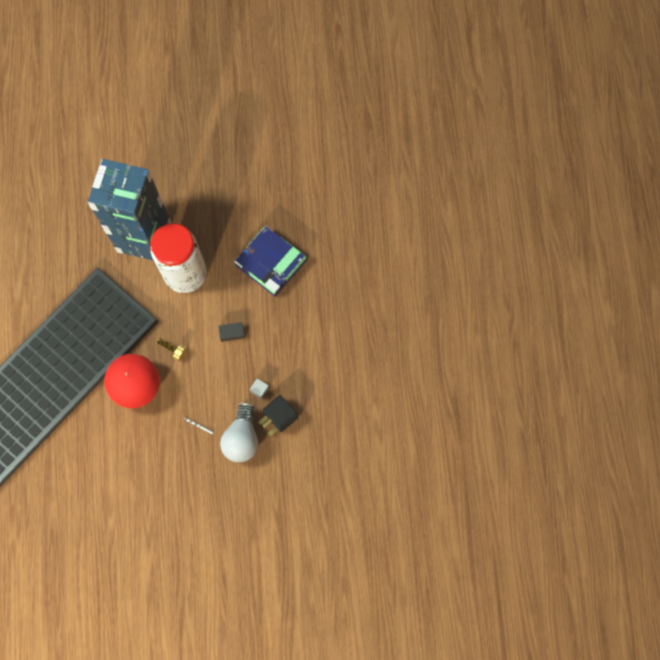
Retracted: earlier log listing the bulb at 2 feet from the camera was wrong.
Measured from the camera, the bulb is 5 feet away.
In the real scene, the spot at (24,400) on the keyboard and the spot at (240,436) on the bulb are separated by 1 foot, point to point.
